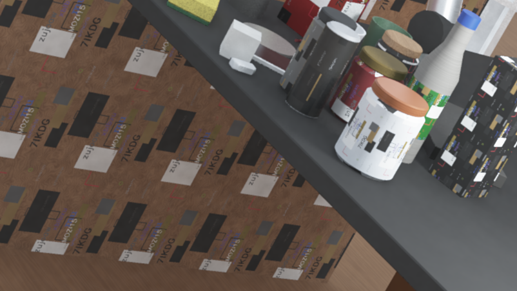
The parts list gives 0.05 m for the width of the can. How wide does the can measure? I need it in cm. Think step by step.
Real span: about 5.0 cm (your figure)
No estimate is needed, so the answer is 5.0 cm.
